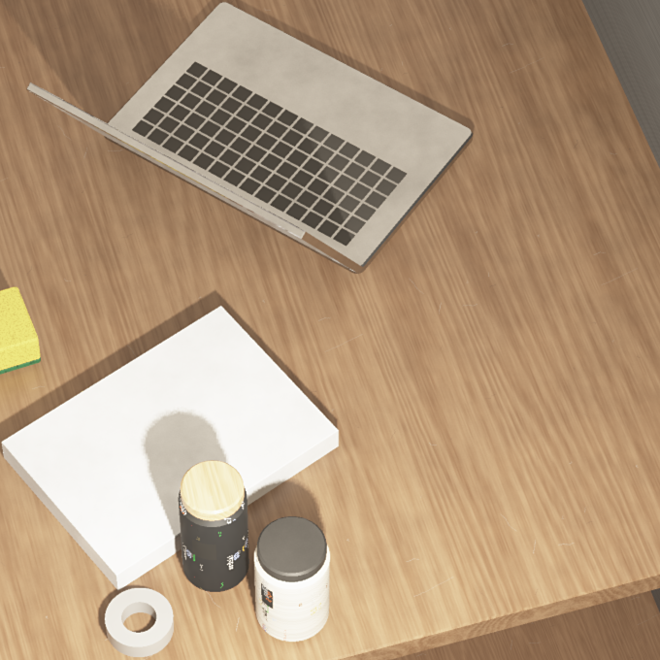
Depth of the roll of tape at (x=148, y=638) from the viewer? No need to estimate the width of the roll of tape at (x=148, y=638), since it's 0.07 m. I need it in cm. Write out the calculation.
Actual size = 7.0 cm (given)
Edge pixels: (106, 622), (173, 622)
Size in the image = 173 - 106 = 67 px
Focal length: about 2900 px
Distance = focal length * actual size / size in the image = 2900 * 7.0 / 67 = 303.0 cm
